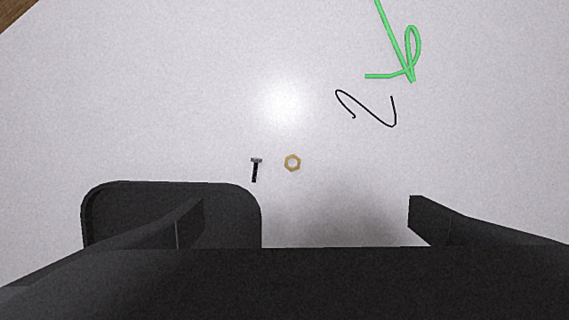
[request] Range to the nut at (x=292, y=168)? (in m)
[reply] 0.371
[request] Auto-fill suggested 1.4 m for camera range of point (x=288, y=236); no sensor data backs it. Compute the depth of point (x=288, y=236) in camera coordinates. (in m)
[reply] 0.4
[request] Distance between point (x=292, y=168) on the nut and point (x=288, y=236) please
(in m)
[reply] 0.124
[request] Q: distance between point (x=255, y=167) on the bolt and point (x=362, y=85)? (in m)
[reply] 0.214
